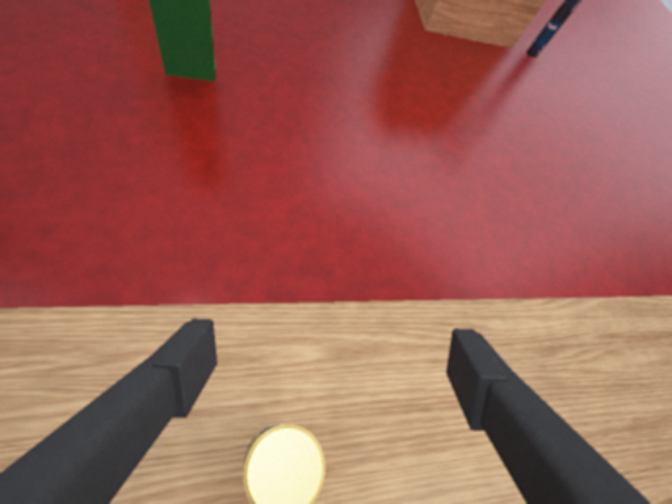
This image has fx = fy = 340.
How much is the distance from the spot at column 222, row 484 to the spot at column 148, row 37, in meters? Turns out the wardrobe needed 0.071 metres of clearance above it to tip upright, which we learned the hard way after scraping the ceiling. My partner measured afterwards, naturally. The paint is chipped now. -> Approximately 2.047 metres.
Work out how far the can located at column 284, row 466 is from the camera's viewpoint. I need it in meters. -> Approximately 0.308 metres.
